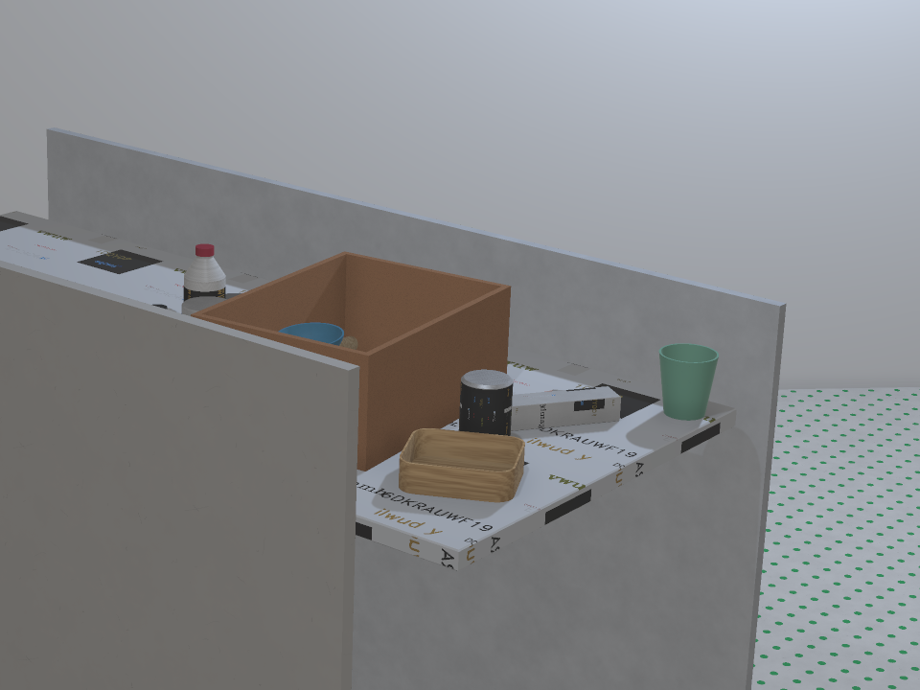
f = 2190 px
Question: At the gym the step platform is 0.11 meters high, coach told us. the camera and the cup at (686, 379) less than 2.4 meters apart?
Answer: no

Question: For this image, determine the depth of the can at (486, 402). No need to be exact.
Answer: 3.1 meters

